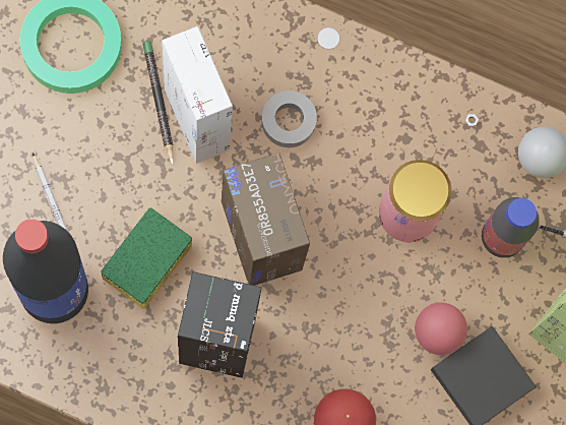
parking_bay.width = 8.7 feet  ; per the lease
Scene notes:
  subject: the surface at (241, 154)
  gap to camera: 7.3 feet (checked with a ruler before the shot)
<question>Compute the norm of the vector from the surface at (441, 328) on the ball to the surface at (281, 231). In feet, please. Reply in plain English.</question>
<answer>0.7 feet</answer>
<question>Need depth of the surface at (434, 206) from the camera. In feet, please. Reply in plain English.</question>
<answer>It's 6.9 feet away.</answer>
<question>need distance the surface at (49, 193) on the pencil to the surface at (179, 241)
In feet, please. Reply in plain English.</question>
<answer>0.5 feet</answer>
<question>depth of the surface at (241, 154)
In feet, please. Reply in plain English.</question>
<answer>The camera is 7.3 feet from the surface at (241, 154).</answer>
